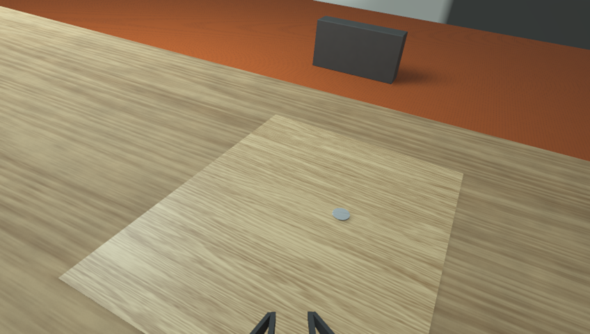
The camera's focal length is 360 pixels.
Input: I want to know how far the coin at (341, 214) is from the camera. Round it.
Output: 45 cm from the camera.
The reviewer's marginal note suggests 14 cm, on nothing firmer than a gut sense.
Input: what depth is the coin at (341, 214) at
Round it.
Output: I'd say 45 cm.
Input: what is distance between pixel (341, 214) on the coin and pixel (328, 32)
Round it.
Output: About 234 cm.
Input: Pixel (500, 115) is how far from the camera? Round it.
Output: Approximately 227 cm.
